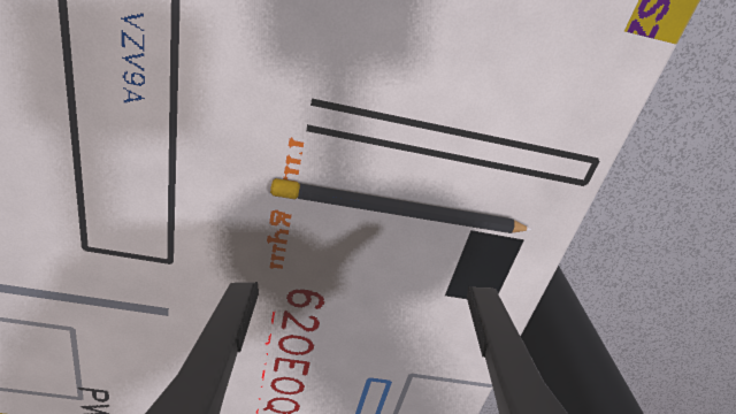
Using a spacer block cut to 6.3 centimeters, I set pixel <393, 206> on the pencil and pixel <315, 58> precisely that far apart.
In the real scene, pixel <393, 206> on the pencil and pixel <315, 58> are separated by 6.3 centimeters, point to point.
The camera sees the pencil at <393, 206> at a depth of 19.1 centimeters.
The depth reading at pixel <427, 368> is 25 centimeters.
